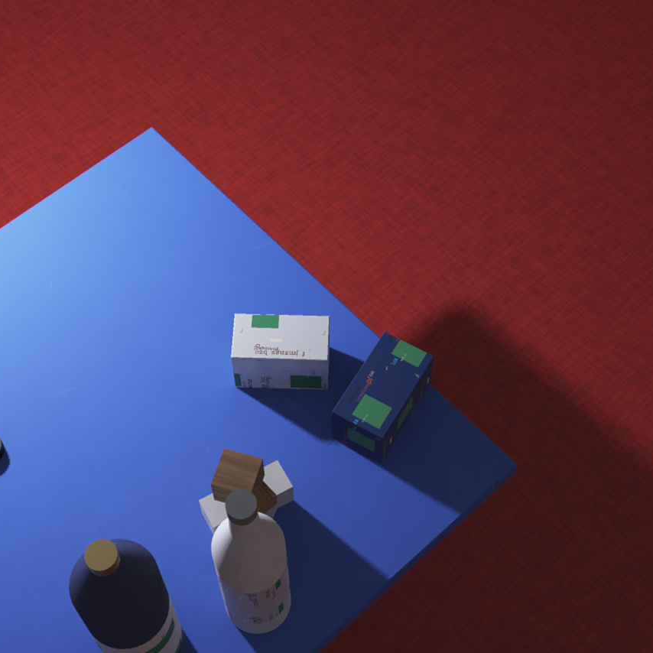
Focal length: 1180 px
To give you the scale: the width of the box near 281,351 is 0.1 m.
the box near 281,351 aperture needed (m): 0.1
